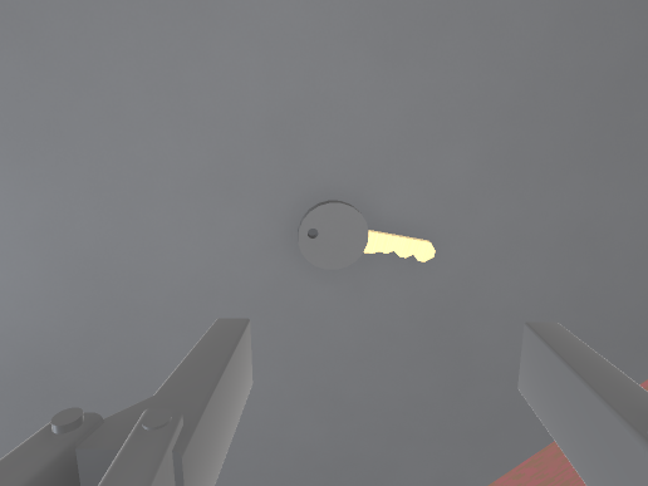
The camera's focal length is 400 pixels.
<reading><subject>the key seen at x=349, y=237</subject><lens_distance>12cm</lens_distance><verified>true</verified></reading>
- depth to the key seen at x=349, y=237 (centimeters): 12
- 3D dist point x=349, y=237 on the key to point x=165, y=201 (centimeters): 5
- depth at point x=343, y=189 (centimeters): 12
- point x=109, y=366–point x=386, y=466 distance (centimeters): 11
